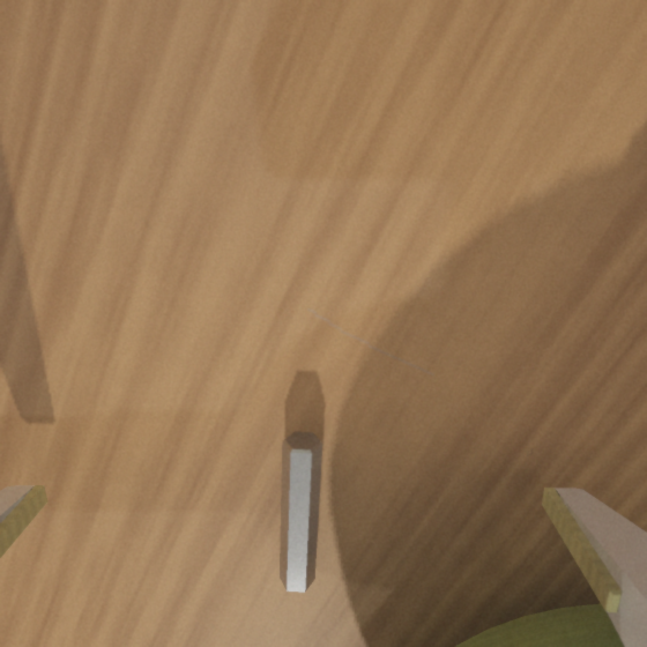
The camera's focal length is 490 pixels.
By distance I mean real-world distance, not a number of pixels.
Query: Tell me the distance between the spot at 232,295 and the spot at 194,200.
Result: about 0.8 inches
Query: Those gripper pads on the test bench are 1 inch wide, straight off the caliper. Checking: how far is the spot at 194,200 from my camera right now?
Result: about 3.6 inches
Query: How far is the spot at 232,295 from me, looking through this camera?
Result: about 3.9 inches
